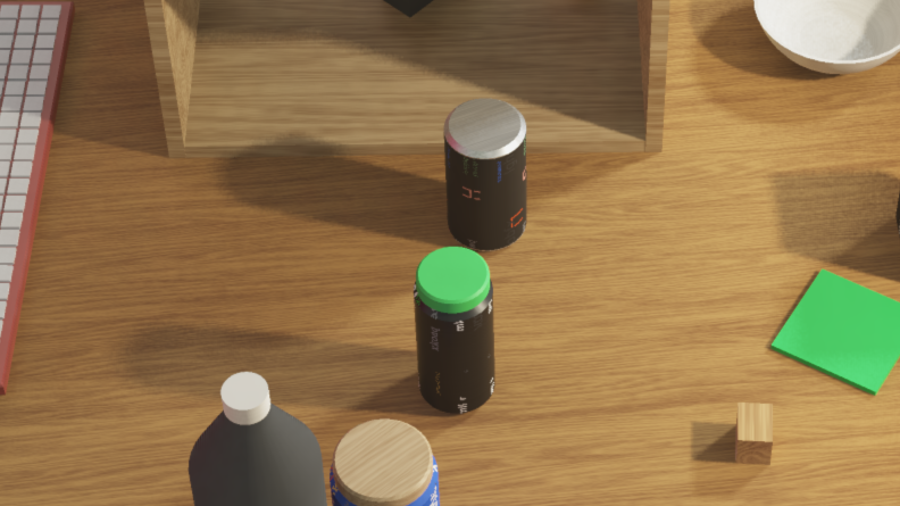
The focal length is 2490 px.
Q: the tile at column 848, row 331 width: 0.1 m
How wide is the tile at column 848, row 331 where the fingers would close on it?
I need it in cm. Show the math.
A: Real size: about 10.0 cm (as stated)
No estimate is needed, so the answer is 10.0 cm.
